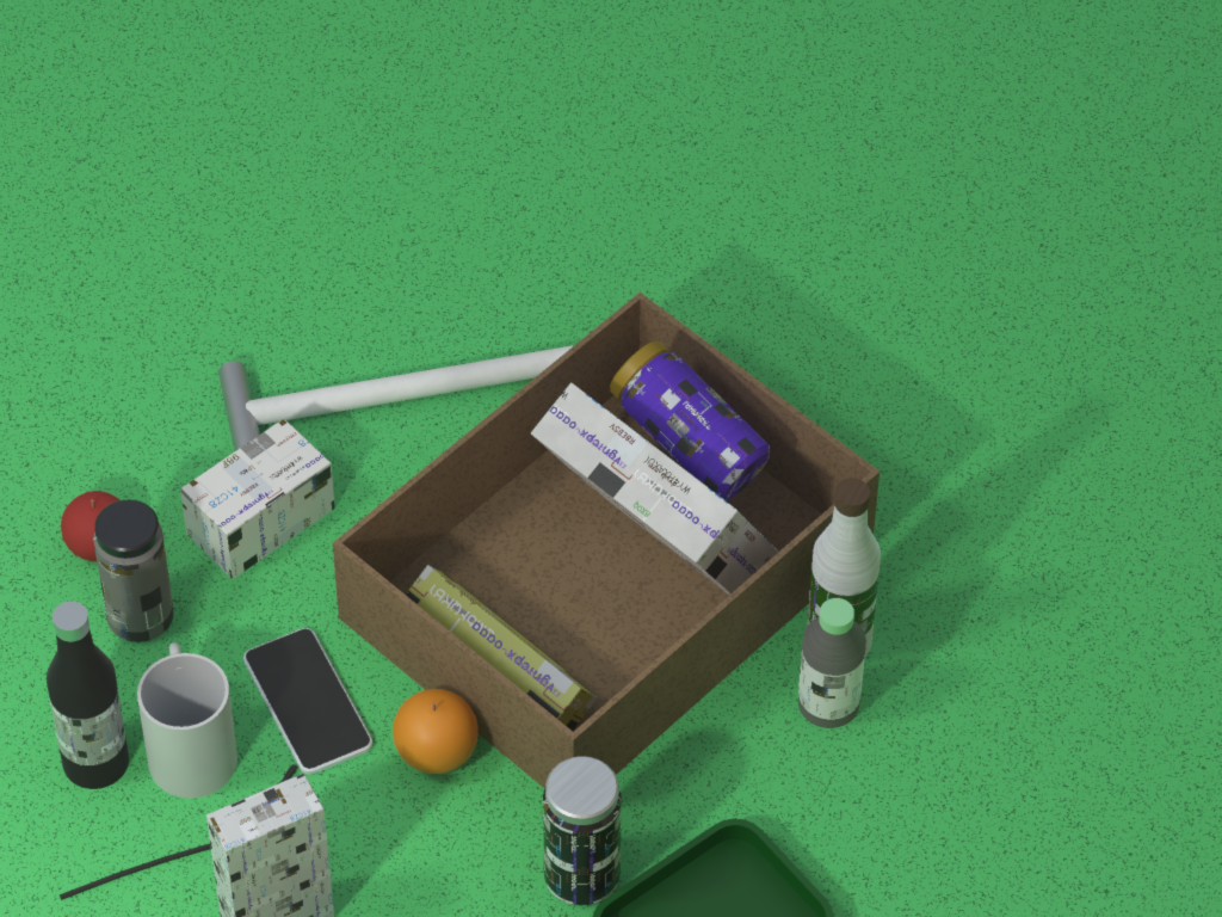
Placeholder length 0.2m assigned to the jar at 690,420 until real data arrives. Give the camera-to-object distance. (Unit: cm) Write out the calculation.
Actual size ≈ 15.7 cm
Edges: (628, 359), (750, 480)
Size in pixels = √((750 − 628)² + (480 − 359)²) = 172 px
Focal length ≈ 4100 px
Depth = focal length × actual size ÷ size in pixels = 4100 × 15.7 ÷ 172 = 374.2 cm
